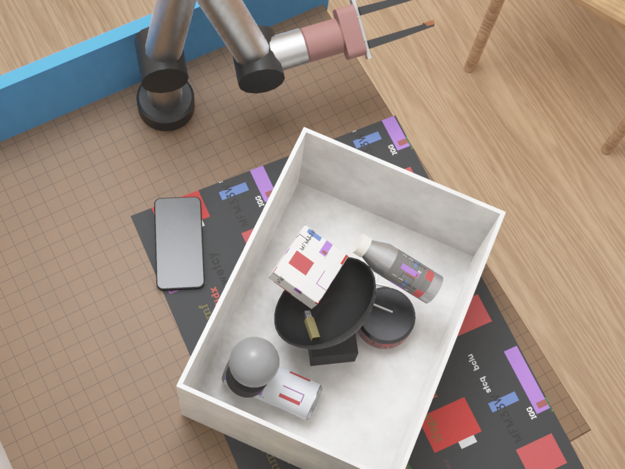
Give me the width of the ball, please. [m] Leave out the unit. 0.06
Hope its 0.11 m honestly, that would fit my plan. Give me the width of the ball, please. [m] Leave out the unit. 0.06
